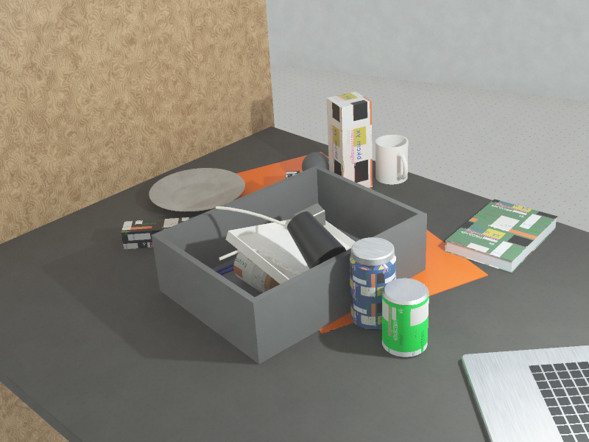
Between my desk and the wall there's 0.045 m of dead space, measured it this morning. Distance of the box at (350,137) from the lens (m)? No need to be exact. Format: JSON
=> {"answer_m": 1.8}
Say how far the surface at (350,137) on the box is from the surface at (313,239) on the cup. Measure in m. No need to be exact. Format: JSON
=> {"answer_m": 0.5}
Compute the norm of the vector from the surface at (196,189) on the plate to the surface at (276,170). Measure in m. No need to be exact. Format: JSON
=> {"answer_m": 0.2}
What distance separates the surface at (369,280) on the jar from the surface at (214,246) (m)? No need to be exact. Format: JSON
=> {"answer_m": 0.4}
